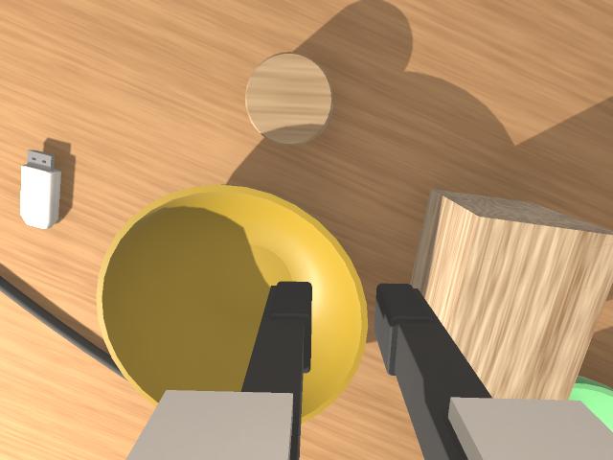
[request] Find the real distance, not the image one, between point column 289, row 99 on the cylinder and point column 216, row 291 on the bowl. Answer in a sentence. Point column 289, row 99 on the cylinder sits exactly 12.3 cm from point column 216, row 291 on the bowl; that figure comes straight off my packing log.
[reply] As the crow flies, point column 289, row 99 on the cylinder to point column 216, row 291 on the bowl is 12.3 cm.
